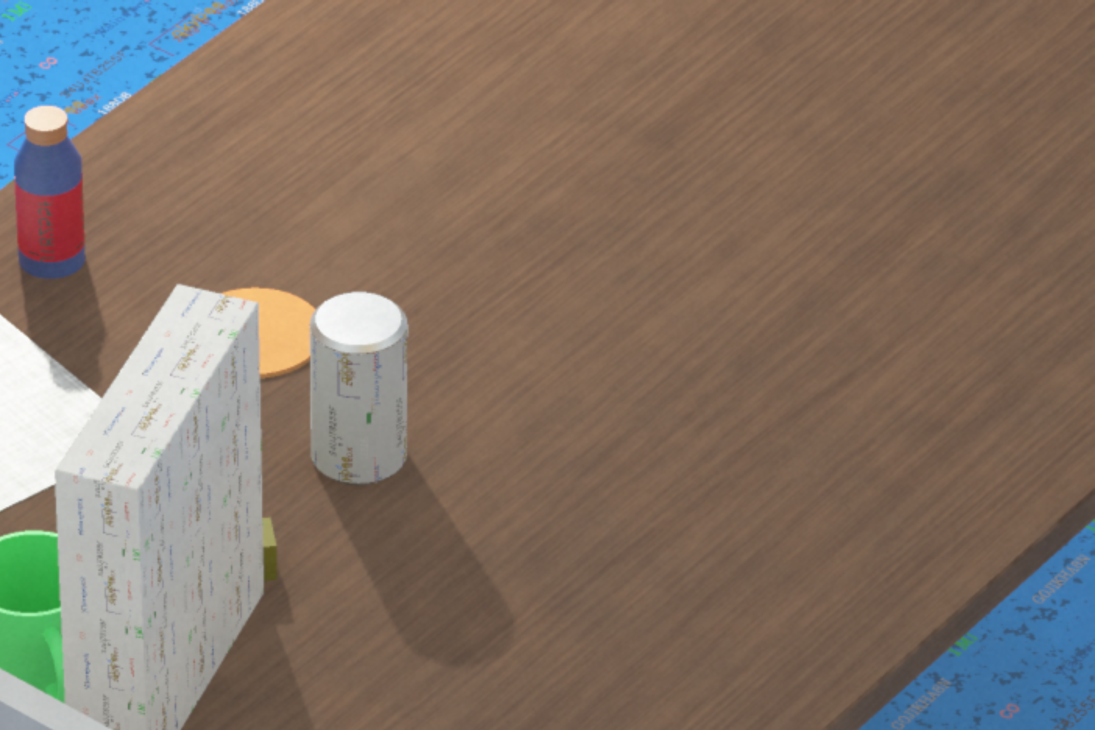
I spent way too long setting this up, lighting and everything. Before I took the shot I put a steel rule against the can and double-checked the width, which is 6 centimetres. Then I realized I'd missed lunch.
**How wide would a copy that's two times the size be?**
12 centimetres

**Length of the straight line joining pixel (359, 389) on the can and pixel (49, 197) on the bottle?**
30 centimetres

